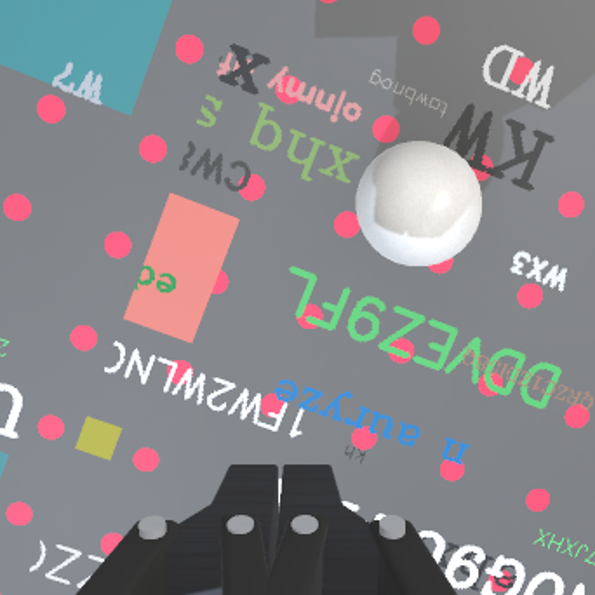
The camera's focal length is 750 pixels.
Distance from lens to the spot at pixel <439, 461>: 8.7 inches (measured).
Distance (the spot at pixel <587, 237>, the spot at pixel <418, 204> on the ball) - 2.5 inches.
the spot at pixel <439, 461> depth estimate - 8.7 inches.
